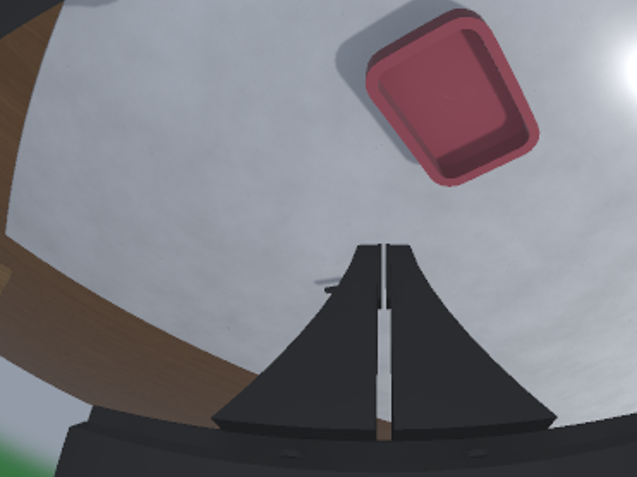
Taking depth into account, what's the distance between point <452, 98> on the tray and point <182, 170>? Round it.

18 cm

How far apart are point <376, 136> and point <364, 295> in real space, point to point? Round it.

16 cm

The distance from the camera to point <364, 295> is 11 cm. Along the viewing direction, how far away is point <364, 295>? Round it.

11 cm

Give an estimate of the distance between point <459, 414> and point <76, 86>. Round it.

30 cm

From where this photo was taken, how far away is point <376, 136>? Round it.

25 cm

